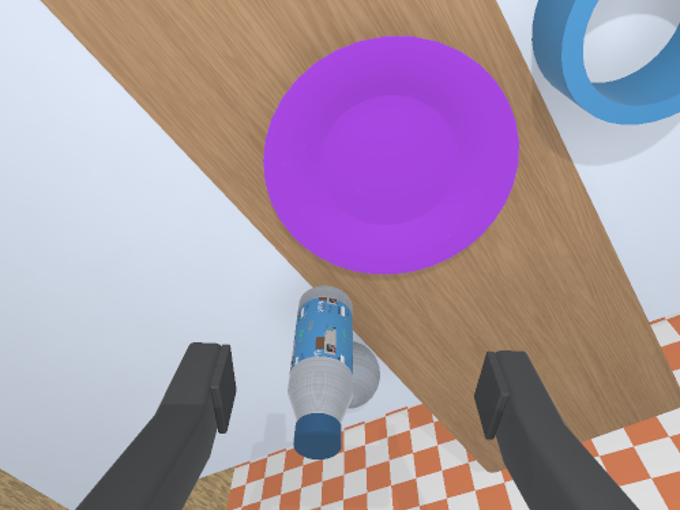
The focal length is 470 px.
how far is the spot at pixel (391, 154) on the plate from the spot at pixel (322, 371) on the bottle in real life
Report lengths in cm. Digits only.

15.3

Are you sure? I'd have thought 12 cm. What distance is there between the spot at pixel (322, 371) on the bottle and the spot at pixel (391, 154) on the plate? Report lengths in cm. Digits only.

15.3

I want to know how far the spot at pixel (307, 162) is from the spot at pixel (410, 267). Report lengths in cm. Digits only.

11.2

